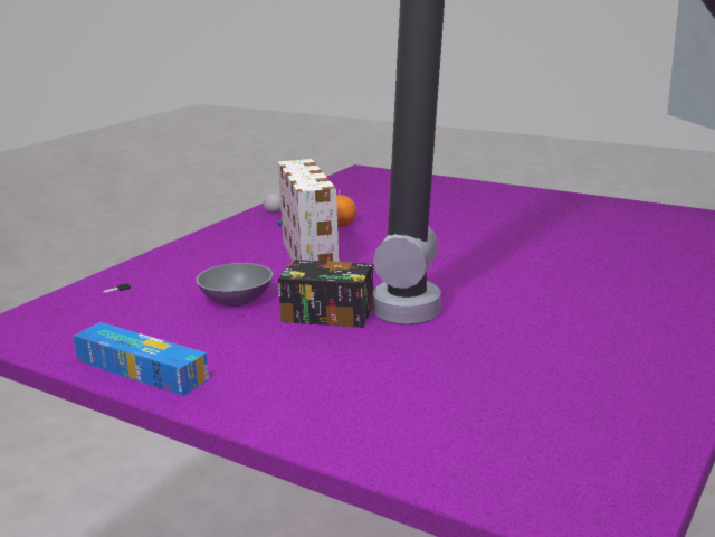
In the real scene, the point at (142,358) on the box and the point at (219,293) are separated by 21.7 cm, point to point.
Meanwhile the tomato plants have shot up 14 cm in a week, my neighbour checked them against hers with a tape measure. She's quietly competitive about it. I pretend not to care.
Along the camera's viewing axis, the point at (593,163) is 509.5 cm out.
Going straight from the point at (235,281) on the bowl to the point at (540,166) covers 401.8 cm.
